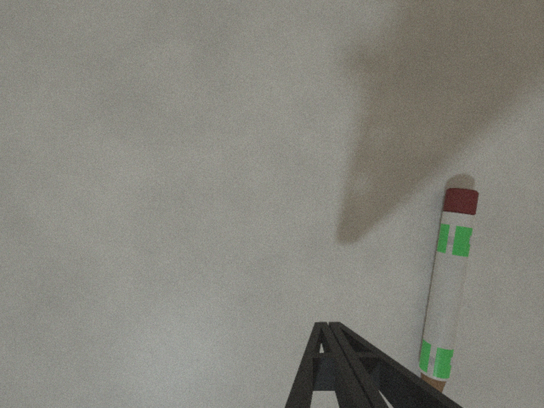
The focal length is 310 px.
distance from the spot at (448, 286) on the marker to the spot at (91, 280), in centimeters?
18.1 cm

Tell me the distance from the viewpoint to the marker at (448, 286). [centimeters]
15 cm

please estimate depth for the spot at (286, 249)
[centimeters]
16.3 cm

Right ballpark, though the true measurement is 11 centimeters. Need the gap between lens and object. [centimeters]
11 cm

